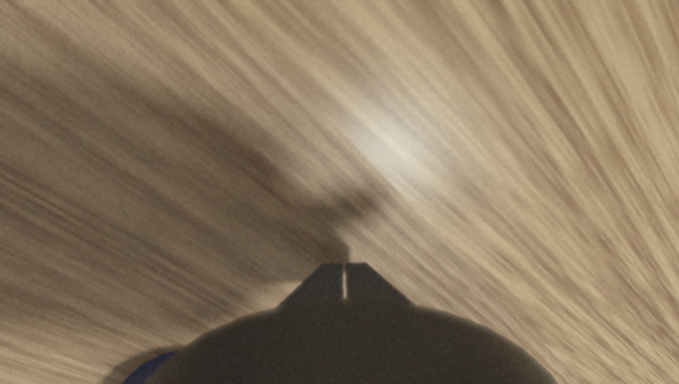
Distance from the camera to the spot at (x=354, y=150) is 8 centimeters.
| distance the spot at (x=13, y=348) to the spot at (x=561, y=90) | 15.7 centimeters |
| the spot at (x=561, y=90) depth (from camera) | 9 centimeters |
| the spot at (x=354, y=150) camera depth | 8 centimeters |
